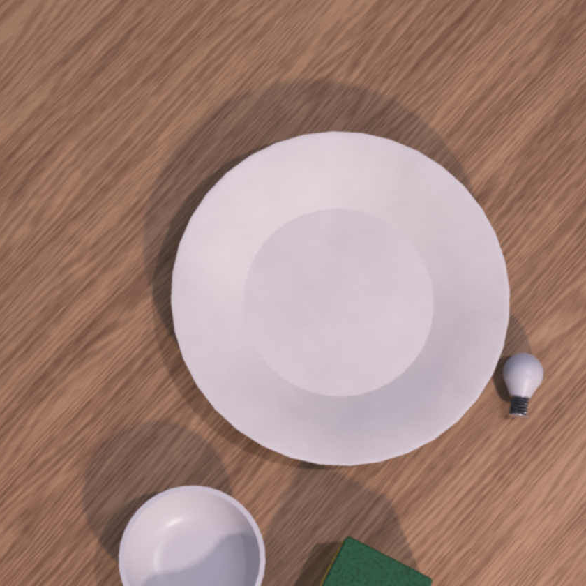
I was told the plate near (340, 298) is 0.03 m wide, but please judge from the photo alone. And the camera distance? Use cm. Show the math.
Physical size ≈ 20.2 cm
Edges: (173, 319), (507, 277)
Size in pixels = √((507 − 173)² + (319 − 277)²) = 337 px
Focal length ≈ 2220 px
Depth = focal length × physical size ÷ size in pixels = 2220 × 20.2 ÷ 337 = 133.1 cm
